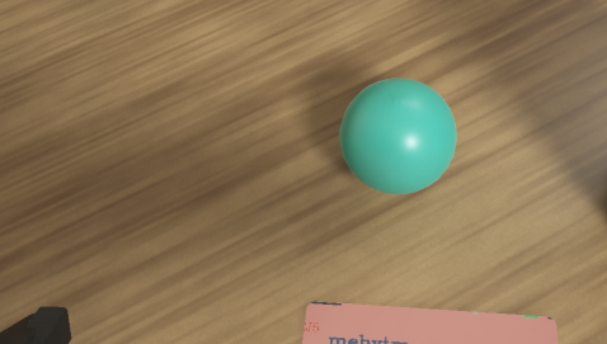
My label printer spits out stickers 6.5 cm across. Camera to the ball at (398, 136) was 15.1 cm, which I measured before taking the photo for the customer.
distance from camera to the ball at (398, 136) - 15.1 cm
